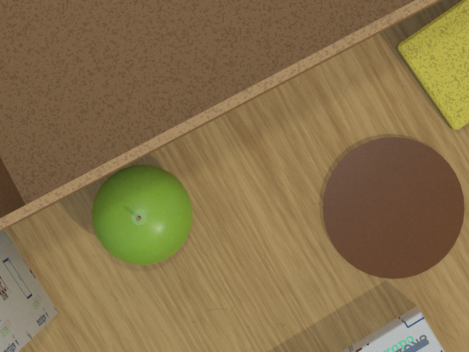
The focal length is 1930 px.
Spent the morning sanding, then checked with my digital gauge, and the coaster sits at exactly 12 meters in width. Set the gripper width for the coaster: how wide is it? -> It looks closer to 0.09 meters, so I'd double-check that 12 meters.
